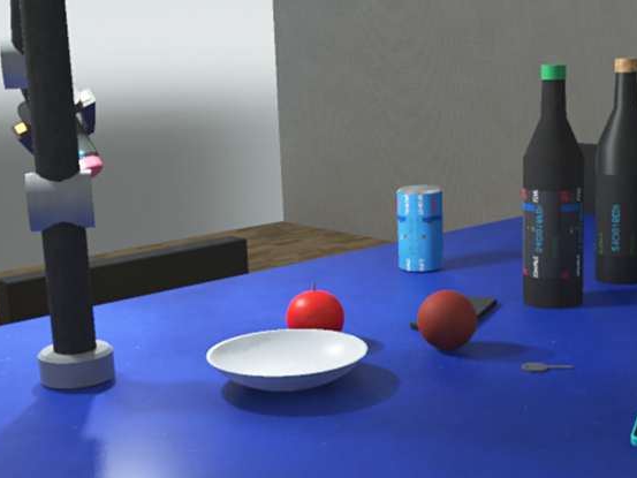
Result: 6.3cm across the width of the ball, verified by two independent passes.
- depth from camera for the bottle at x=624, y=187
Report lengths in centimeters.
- Approximately 143.6cm
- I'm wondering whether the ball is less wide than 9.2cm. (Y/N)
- Y
